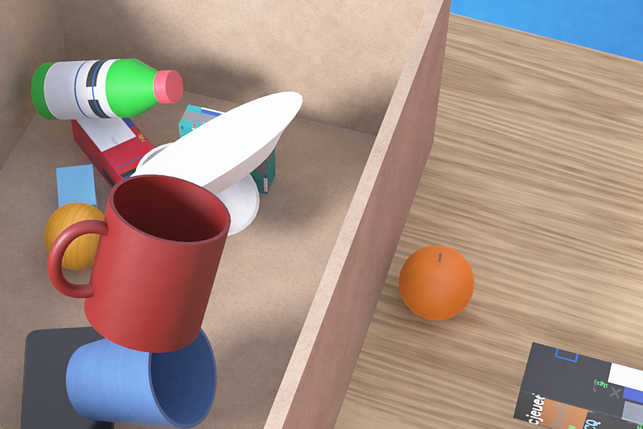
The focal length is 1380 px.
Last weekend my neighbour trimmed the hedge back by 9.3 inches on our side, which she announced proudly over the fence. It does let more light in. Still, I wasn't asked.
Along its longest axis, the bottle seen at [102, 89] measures 5.8 inches.
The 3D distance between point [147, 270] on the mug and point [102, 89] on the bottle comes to 13.8 inches.
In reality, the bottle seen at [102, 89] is 2.1 inches wide.
